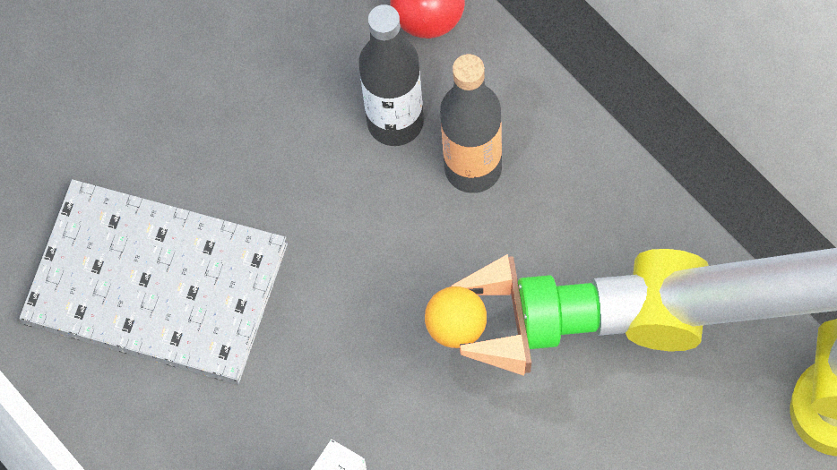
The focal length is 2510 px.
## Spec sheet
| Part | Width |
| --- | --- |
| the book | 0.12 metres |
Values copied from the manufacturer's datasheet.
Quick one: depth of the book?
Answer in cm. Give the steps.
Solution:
True size = 12.0 cm (as stated)
Endpoints: (132, 355), (174, 207)
Size in pixels = √((174 - 132)² + (355 - 207)²) = 154 px
Depth = focal length × true size / size in pixels = 2510 × 12.0 / 154 = 195.6 cm
